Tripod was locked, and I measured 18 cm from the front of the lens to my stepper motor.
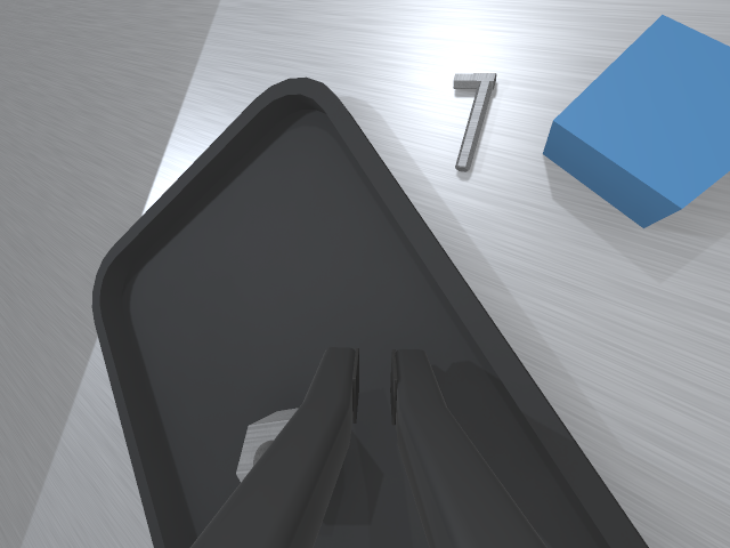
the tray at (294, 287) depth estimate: 13.2 cm.
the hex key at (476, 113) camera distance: 10.7 cm.
